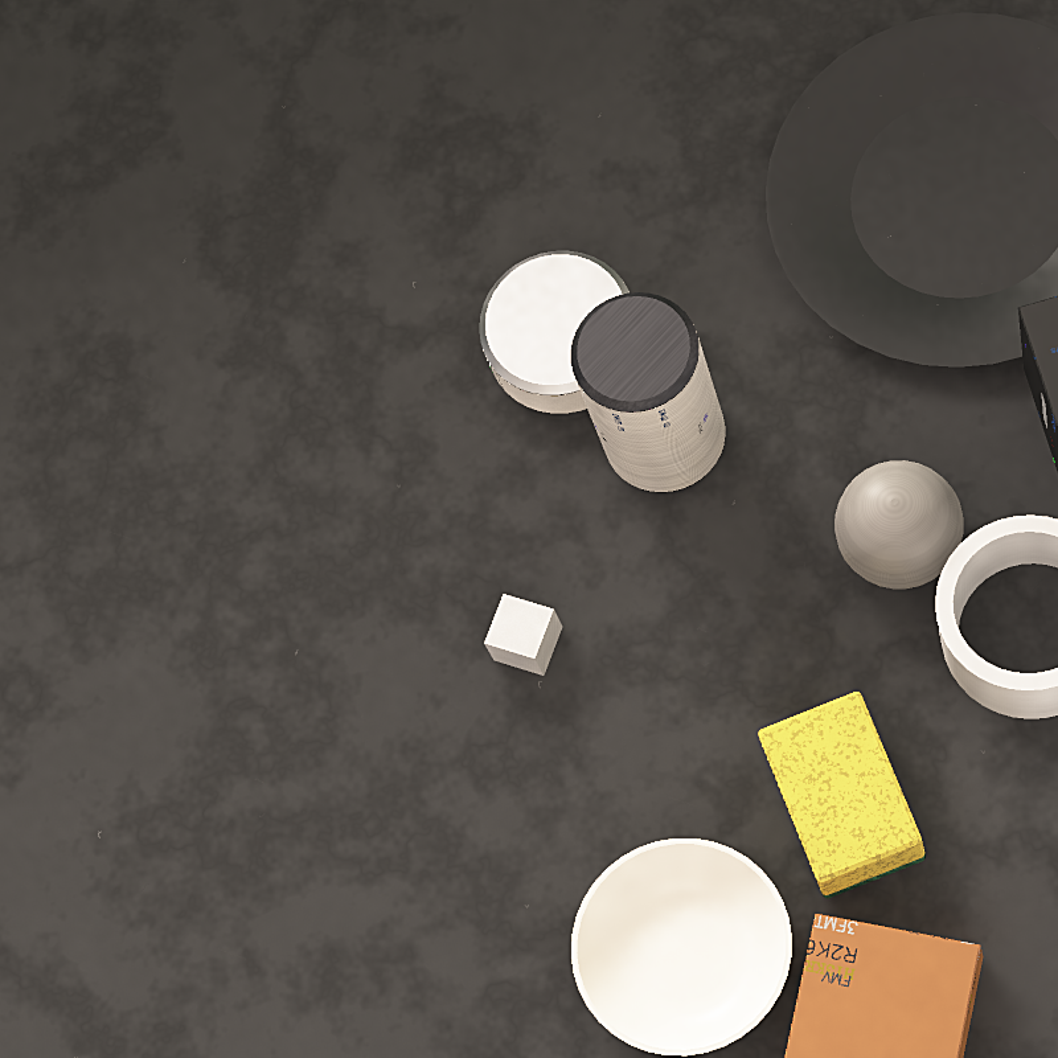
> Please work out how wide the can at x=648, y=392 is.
0.2 feet
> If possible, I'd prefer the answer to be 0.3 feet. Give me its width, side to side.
0.2 feet
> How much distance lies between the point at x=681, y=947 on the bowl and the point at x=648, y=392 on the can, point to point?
0.9 feet
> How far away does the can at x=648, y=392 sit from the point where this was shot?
5.7 feet
